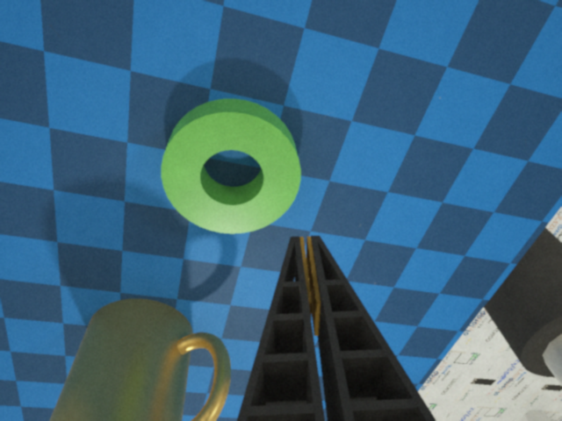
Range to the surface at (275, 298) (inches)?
Its depth is about 4 in.
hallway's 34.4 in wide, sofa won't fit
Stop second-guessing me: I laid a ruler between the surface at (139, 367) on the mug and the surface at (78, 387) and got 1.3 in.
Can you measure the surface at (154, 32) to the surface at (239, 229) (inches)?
Straight line: 4.2 in.
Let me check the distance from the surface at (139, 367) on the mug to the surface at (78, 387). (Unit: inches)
No need to estimate: it's 1.3 in.
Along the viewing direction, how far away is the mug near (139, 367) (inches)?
9.1 in from the camera.
